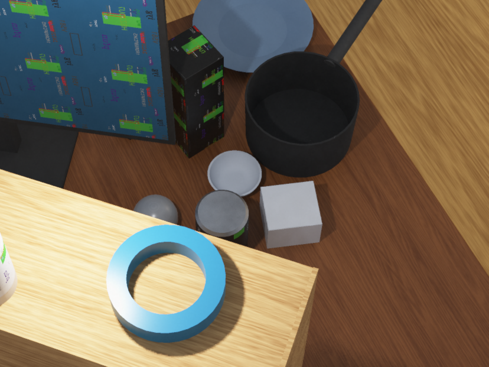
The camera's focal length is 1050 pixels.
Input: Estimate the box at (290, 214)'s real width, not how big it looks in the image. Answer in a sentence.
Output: I'd say 3.3 inches.
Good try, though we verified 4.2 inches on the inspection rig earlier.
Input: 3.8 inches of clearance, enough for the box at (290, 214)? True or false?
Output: False
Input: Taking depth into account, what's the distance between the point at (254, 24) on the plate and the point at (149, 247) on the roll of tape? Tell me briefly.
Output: Straight line: 40.7 inches.
